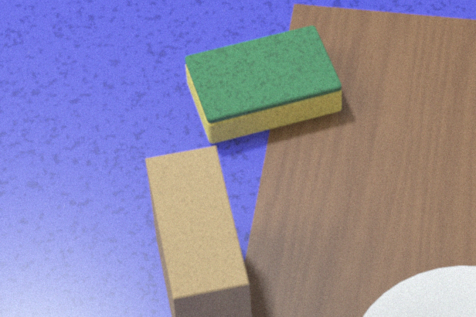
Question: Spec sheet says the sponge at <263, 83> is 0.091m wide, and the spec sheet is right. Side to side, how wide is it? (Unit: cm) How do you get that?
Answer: Actual size = 9.1 cm (from the question)
So the width is 9.1 cm.
